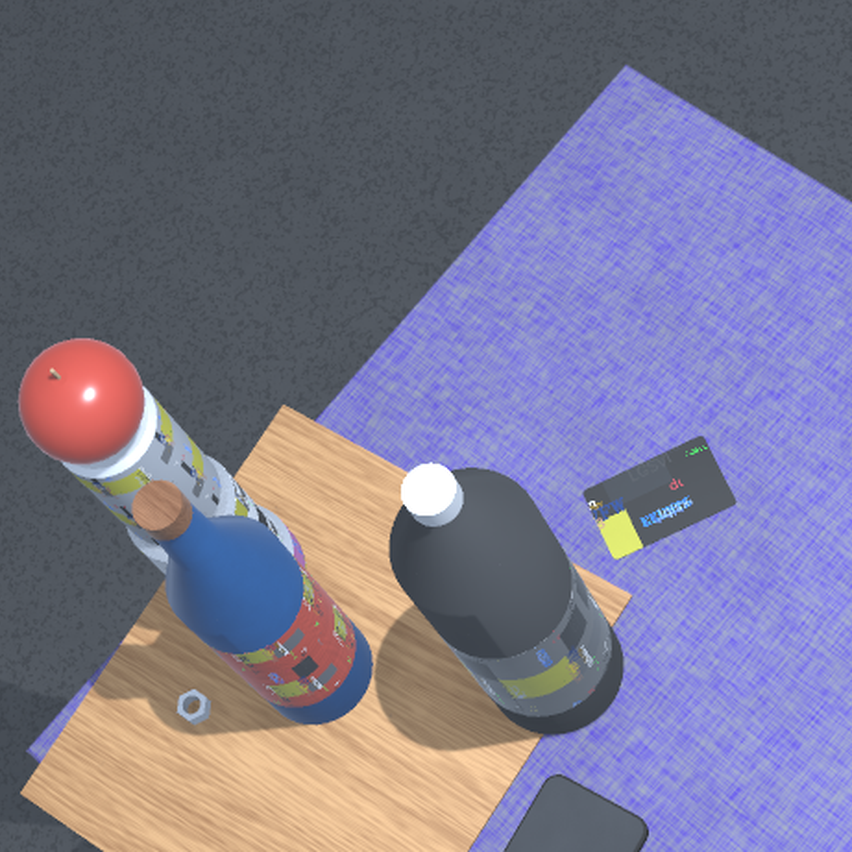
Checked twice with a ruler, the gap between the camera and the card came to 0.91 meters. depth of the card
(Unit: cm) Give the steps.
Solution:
Distance ≈ 91.0 cm (given)
So the depth is 91.0 cm.
